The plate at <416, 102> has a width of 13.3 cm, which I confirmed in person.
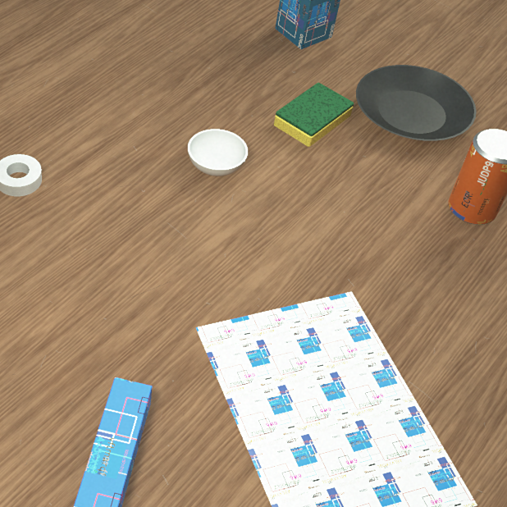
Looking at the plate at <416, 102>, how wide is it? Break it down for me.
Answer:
Physical span = 13.3 cm, as given
No estimate is needed, so the answer is 13.3 cm.
